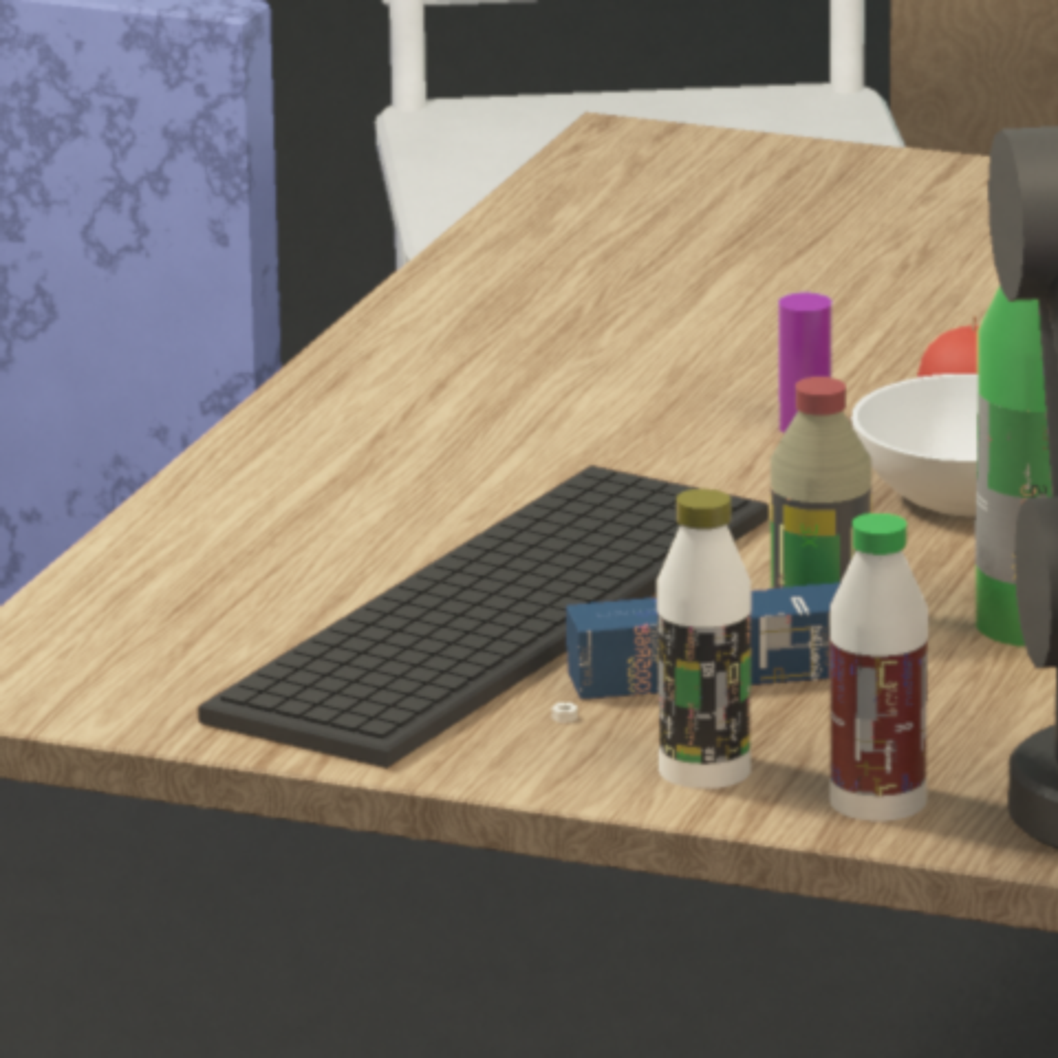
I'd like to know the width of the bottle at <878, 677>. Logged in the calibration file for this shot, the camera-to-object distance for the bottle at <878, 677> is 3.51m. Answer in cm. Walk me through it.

Depth = 351.0 cm (given)
Opposite edges: (832, 666), (926, 666)
Size in pixels = 926 - 832 = 94 px
Focal length ≈ 6760 px
Real size = depth · size in pixels / focal length = 351.0 · 94 / 6760 = 4.9 cm
